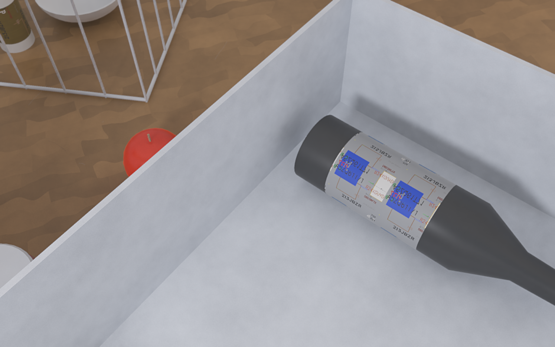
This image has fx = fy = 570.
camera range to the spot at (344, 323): 54.4cm
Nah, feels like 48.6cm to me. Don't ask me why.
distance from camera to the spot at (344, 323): 54.4cm
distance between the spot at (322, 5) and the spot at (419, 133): 27.9cm
